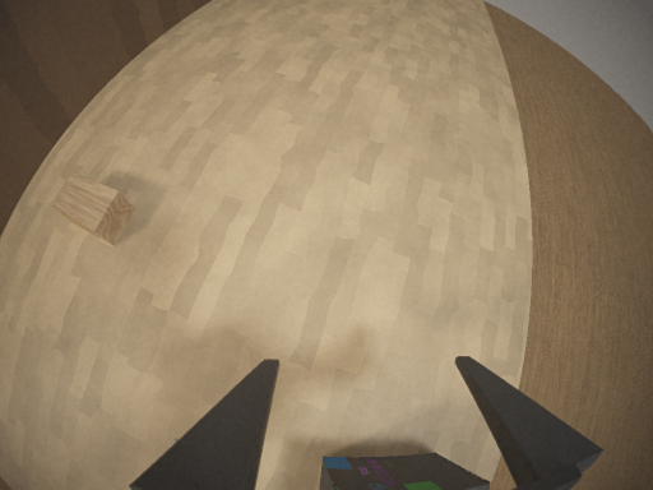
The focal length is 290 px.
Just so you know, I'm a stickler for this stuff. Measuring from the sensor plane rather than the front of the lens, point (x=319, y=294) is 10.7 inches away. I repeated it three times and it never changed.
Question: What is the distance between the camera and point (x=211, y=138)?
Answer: 12.8 inches.

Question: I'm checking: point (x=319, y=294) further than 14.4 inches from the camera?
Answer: No.

